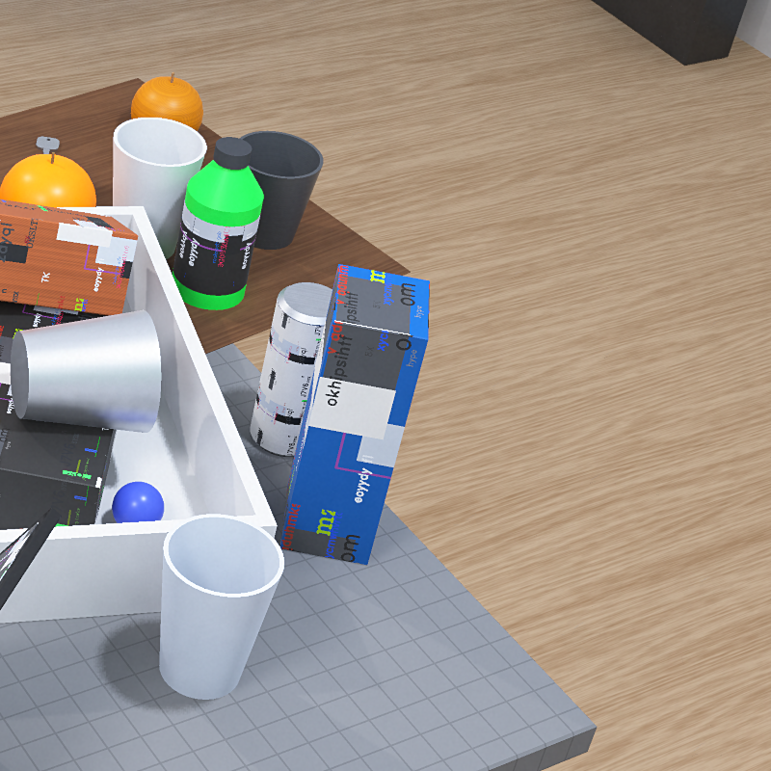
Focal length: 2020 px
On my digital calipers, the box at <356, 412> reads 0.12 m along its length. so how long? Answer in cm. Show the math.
True size = 12.0 cm (given)
There's nothing to calculate: the length is 12.0 cm.
